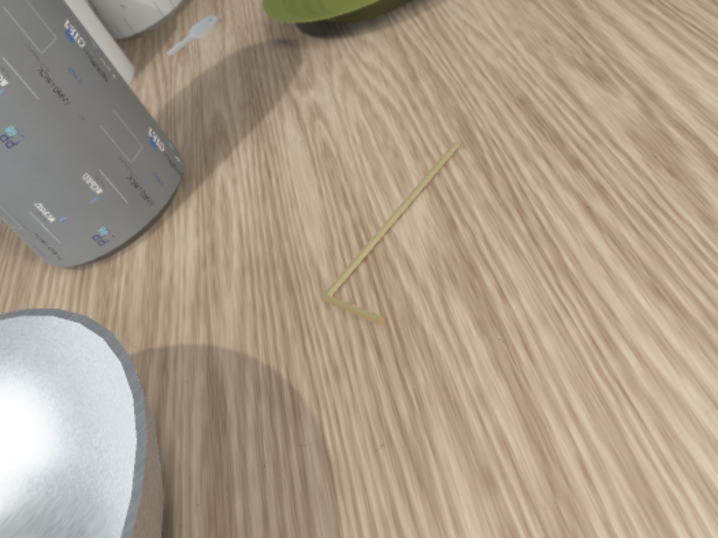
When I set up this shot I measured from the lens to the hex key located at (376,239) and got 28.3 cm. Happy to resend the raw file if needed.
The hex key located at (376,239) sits 28.3 cm from the camera.
